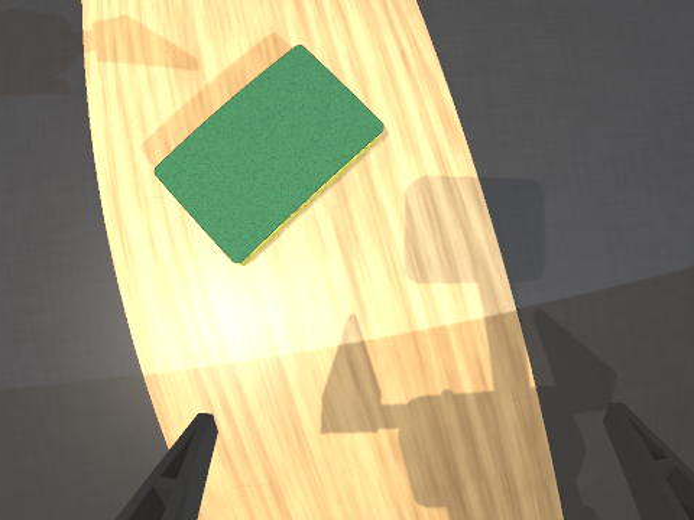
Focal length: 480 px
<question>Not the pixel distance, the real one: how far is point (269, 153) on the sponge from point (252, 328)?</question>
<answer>Just about 101 mm.</answer>
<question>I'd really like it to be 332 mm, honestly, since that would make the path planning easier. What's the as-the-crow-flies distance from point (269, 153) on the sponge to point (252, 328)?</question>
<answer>It's about 101 mm.</answer>
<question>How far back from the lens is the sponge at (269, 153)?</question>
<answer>It's roughly 255 mm from the lens.</answer>
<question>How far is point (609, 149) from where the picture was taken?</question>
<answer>Somewhere near 300 mm.</answer>
